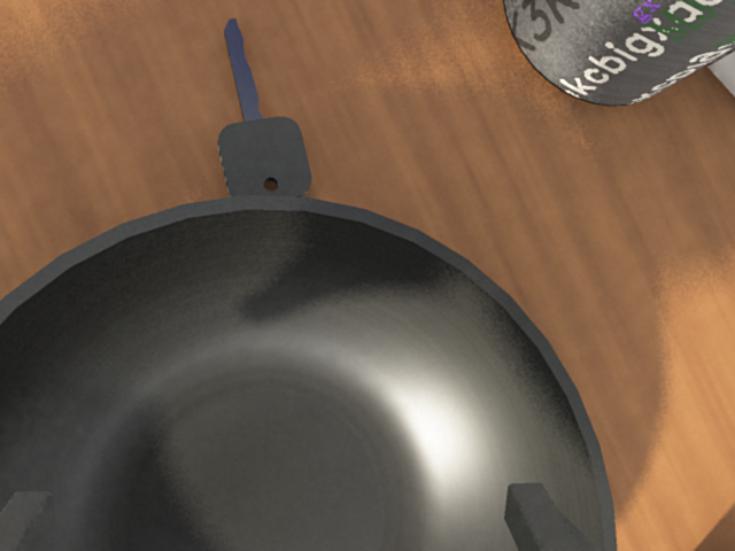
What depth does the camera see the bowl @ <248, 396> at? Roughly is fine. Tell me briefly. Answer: Approximately 15 cm.
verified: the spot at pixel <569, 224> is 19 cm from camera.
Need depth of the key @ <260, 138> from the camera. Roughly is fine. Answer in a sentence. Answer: It's 16 cm away.
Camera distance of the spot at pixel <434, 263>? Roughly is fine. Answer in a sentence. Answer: It's 13 cm away.
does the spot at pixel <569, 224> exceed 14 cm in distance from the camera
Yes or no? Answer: yes
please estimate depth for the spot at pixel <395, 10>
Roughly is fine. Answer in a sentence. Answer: That's 18 cm.
